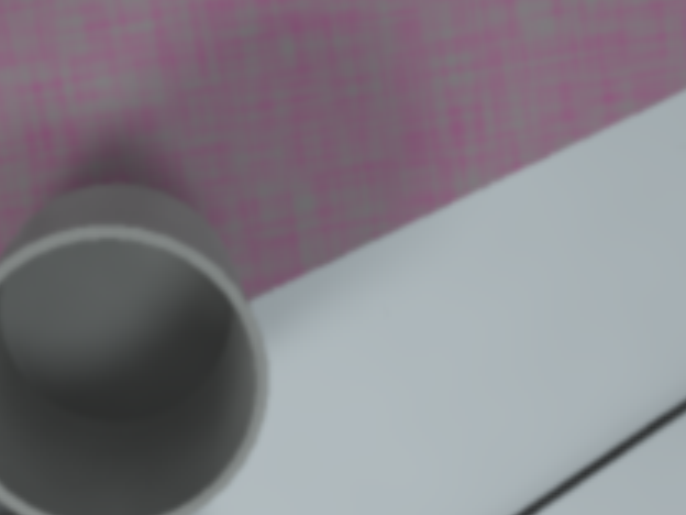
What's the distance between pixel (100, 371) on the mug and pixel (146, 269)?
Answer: 36 mm.
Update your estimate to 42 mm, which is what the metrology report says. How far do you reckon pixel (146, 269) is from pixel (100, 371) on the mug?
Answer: 42 mm.
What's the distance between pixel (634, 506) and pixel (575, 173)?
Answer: 136 mm.
